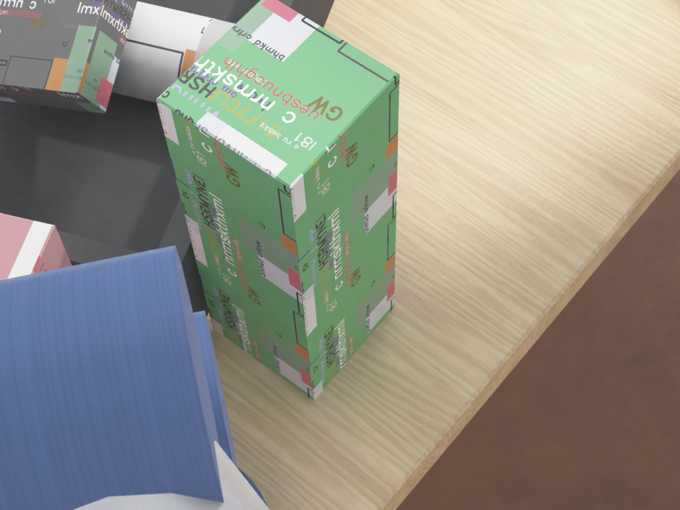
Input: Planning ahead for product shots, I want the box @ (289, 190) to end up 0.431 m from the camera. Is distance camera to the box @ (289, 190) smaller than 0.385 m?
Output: Nope.
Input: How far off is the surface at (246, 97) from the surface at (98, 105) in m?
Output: 0.2 m.
